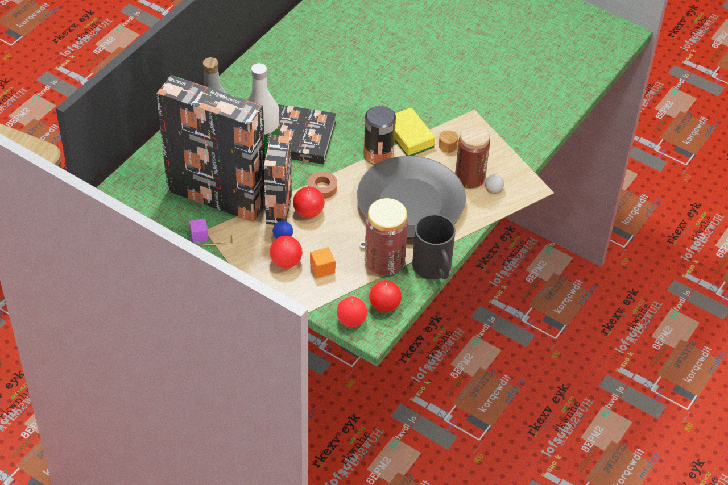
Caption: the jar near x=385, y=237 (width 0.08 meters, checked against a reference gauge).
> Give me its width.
0.08 meters wide.
